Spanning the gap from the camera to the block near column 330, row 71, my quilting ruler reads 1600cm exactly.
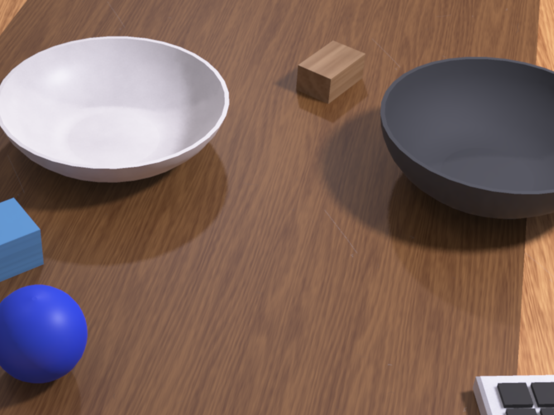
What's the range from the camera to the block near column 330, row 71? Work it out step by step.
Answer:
1600cm can't be right, so I'll go by the picture.
Real size ~ 3.8 cm
Endpoints: (316, 52), (345, 90)
Size in pixels = sqrt((345 - 316)**2 + (90 - 52)**2) = 48 px
Focal length ~ 1120 px
Distance from the camera = focal length * real size / size in pixels = 1120 * 3.8 / 48 = 88.7 cm
